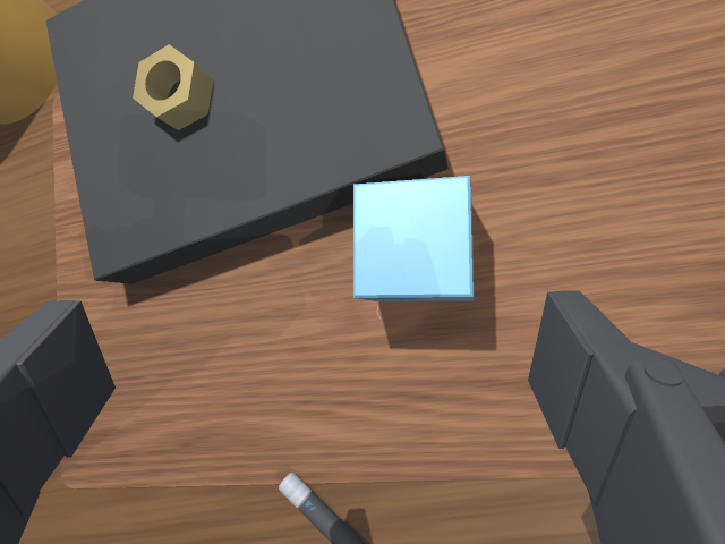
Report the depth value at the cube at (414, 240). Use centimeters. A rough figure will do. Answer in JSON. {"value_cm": 18}
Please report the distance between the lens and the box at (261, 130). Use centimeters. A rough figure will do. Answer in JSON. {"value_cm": 23}
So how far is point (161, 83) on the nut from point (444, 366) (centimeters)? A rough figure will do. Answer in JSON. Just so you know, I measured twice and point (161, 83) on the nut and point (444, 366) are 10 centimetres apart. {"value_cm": 10}
